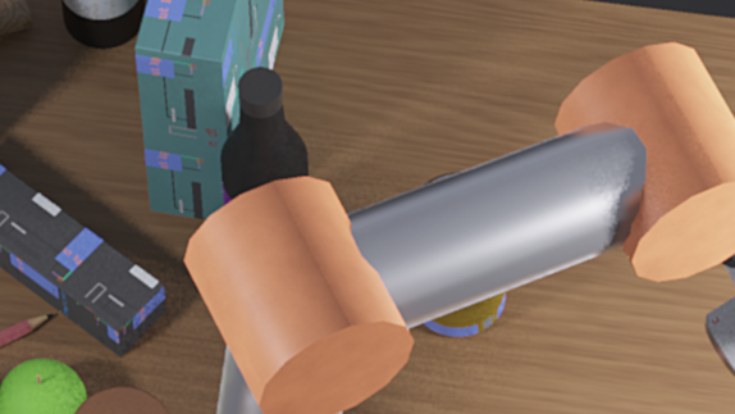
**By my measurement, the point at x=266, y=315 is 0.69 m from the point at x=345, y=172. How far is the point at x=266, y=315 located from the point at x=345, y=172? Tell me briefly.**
I get 0.69 m.

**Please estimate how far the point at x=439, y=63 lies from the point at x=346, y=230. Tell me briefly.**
0.7 m

